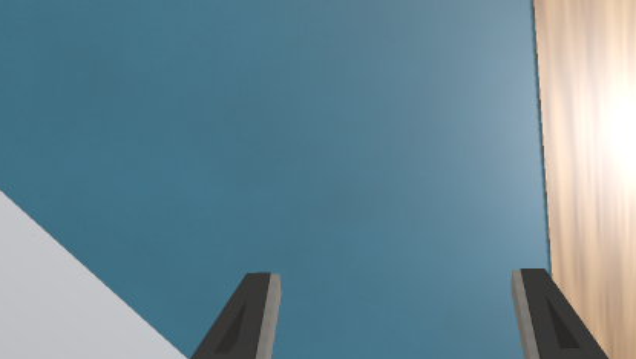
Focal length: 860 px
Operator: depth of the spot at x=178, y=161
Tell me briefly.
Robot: Roughly 0.258m.
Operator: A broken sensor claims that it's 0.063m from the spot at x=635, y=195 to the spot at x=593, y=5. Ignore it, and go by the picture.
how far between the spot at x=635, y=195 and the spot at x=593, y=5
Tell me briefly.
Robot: Around 0.062m, point to point.
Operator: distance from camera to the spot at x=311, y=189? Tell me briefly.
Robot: Around 0.26m.
